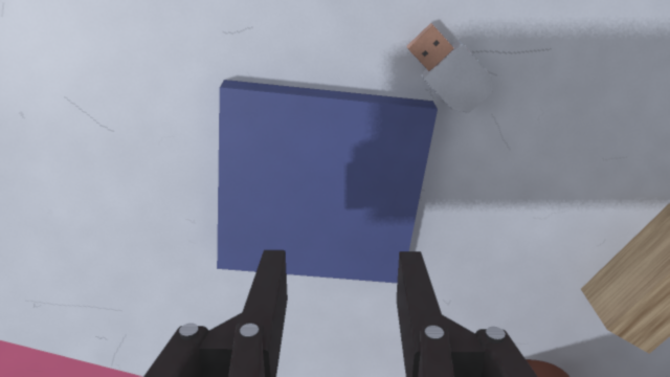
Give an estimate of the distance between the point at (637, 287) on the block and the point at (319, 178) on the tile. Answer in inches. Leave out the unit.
5.5

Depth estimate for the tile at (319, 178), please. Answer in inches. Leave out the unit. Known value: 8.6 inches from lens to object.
8.6

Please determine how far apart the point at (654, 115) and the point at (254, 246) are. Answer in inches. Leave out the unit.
6.6

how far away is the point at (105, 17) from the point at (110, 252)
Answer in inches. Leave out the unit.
4

